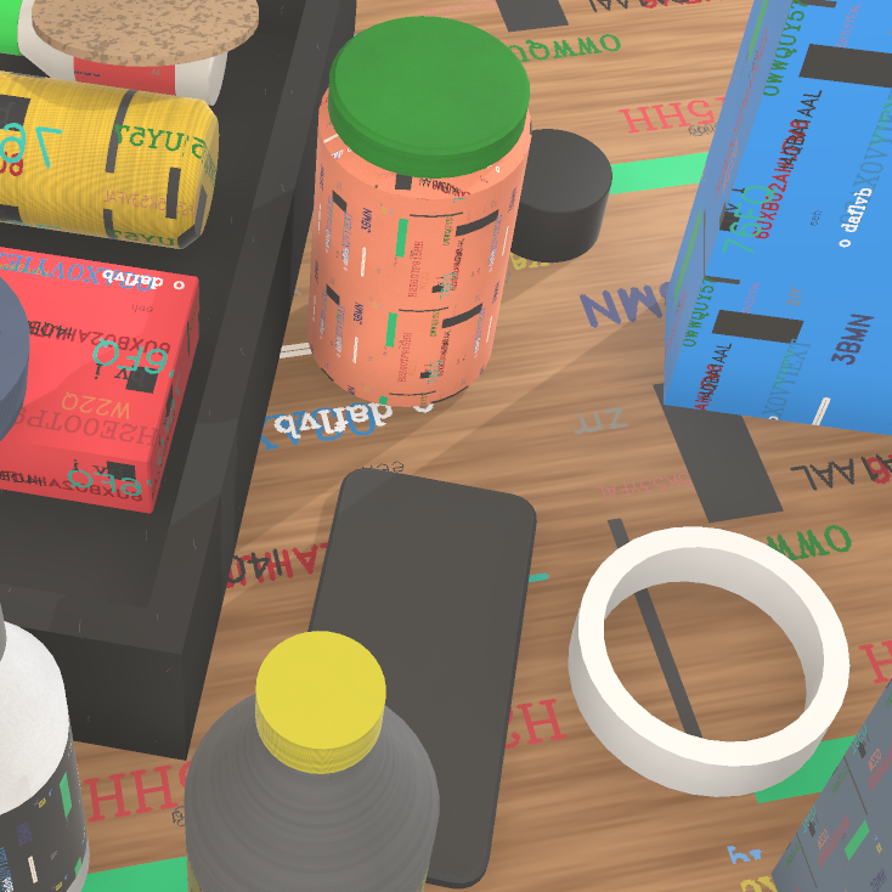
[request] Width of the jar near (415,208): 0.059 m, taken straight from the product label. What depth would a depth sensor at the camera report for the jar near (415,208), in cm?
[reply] 49.2 centimetres
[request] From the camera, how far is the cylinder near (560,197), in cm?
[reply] 59.5 centimetres
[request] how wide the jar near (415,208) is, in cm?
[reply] 5.9 centimetres
